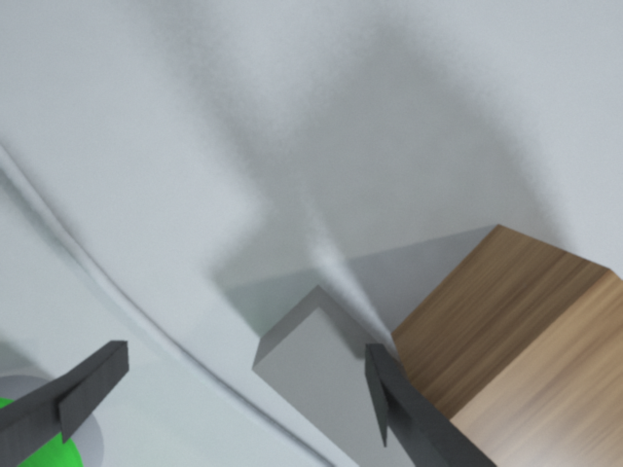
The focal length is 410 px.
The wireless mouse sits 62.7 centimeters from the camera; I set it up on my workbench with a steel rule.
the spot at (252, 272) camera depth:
15.4 centimeters.
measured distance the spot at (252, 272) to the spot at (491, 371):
8.7 centimeters.
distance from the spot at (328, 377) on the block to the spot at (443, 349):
3.9 centimeters.
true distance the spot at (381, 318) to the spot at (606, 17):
12.9 centimeters.
